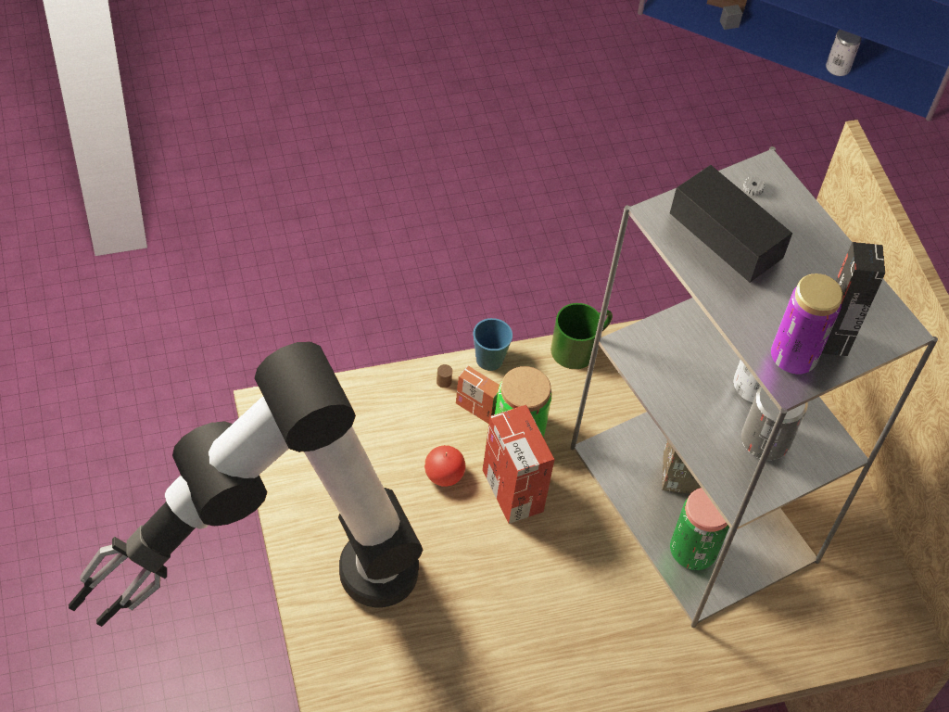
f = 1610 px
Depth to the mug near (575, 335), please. Somewhere near 2.84 metres.
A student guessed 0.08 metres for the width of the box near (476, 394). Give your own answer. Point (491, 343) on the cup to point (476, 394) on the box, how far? About 0.15 metres apart.
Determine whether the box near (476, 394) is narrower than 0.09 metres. yes
